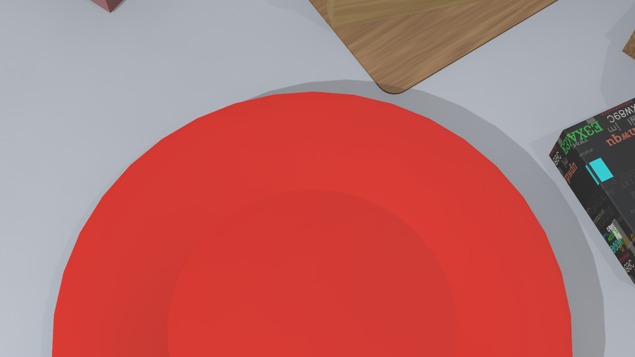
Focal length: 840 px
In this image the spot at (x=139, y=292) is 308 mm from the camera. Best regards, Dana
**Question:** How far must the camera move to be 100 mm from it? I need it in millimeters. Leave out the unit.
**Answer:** 208

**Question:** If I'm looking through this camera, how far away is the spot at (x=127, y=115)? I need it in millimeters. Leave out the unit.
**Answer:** 347

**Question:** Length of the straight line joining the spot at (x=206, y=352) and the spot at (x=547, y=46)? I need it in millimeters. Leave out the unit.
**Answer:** 193

